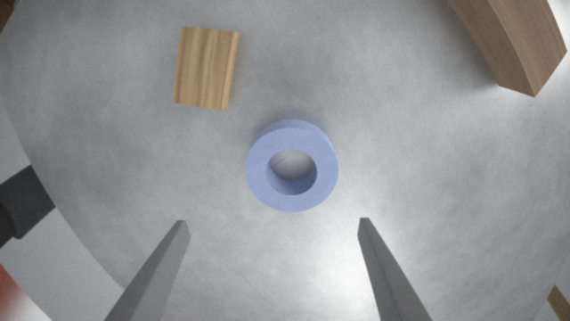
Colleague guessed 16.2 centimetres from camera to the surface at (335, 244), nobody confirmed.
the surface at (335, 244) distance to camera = 20.4 centimetres
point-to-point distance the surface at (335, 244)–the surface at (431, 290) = 14.8 centimetres
